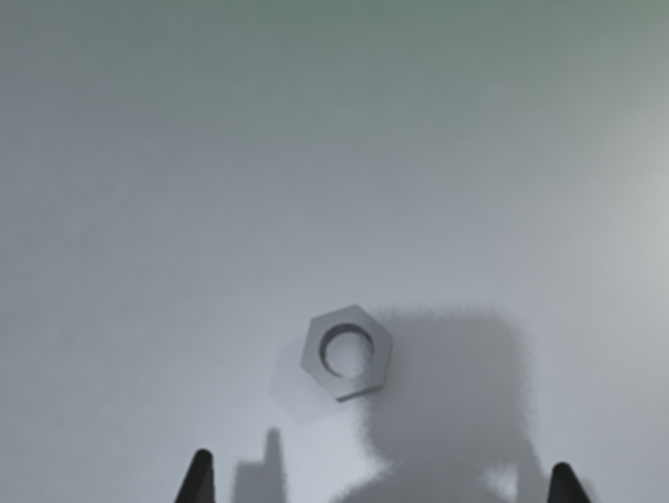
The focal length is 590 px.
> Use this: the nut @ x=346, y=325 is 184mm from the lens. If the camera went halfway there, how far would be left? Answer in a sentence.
That comes to 92mm.
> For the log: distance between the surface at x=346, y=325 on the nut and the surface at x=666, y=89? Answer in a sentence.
It comes to 141mm.
